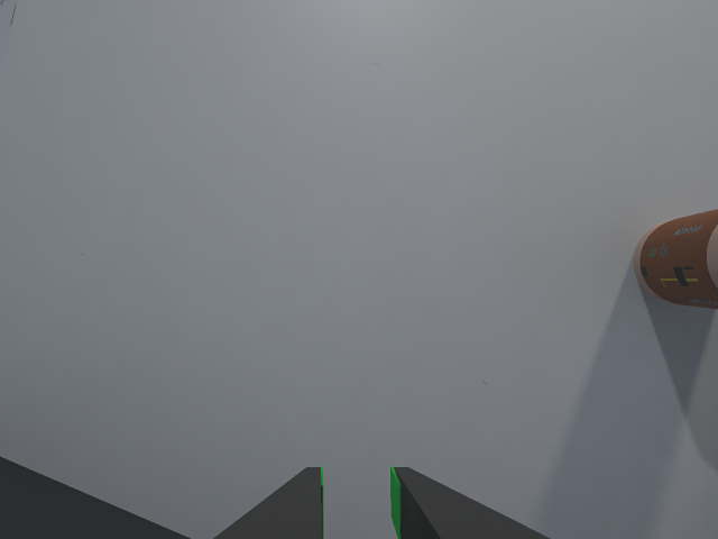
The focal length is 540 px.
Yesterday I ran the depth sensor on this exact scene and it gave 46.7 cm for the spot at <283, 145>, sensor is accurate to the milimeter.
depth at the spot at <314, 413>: 46 cm
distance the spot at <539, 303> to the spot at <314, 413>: 20.4 cm
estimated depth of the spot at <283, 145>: 46.7 cm
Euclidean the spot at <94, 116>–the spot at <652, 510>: 57.5 cm
